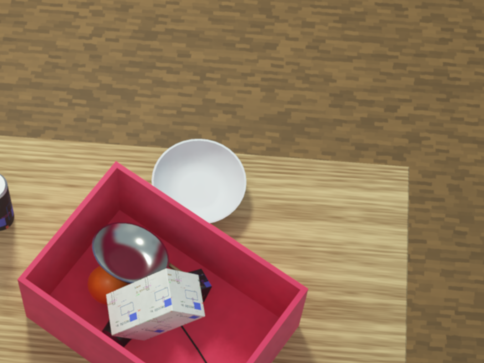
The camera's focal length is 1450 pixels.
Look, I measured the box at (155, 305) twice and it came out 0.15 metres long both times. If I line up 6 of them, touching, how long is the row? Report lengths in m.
0.9
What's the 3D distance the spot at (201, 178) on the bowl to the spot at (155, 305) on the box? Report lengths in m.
0.39
